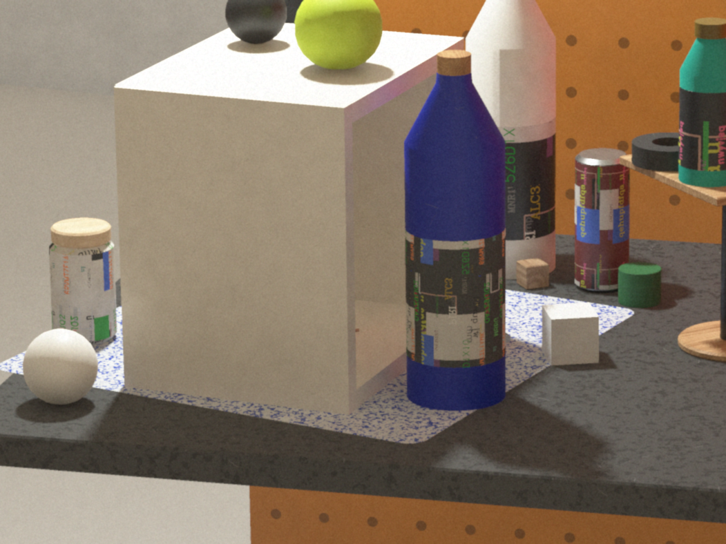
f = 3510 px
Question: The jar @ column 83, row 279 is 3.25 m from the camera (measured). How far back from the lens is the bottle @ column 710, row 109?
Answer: 3.11 m

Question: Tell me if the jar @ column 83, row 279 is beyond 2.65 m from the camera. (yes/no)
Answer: yes

